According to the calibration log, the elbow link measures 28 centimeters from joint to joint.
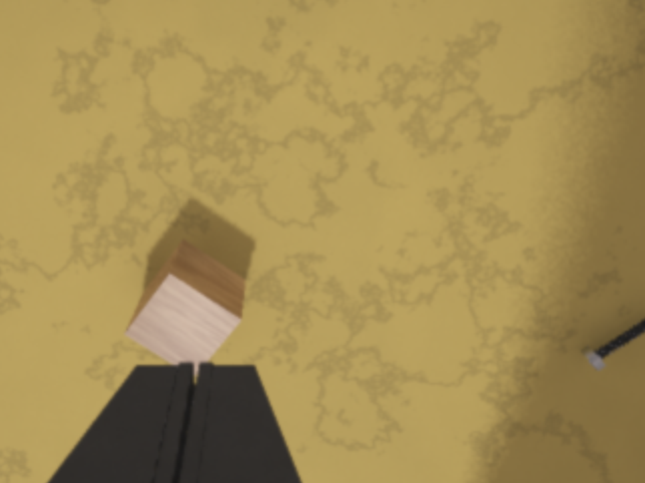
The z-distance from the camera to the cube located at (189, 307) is 19.8 centimeters.
